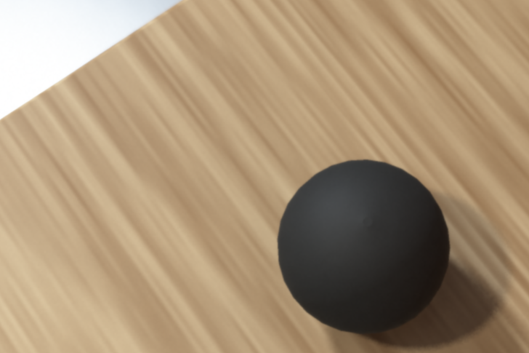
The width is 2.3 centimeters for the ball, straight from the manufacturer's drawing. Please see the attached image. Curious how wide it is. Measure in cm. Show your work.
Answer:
Actual size = 2.3 cm, as given
So the width is 2.3 cm.
